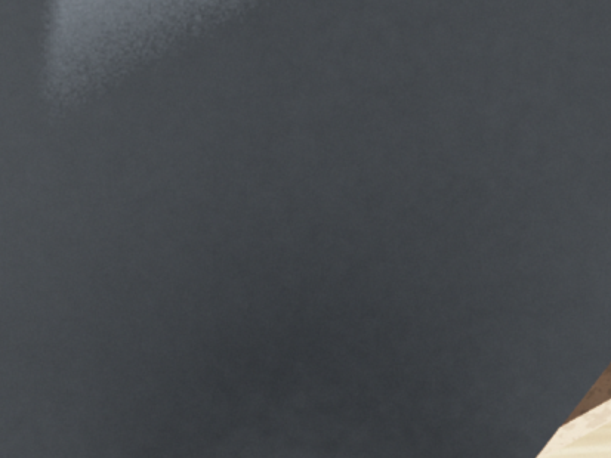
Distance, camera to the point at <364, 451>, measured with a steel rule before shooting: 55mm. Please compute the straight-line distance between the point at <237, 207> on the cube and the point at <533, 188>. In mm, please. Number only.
18
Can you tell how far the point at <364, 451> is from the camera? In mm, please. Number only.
55
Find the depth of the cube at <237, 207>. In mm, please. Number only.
46
